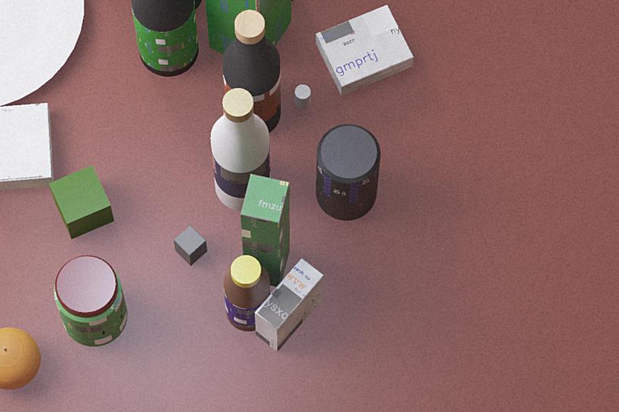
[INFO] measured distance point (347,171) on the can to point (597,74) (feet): 1.1
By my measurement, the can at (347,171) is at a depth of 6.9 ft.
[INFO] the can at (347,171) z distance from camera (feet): 6.9
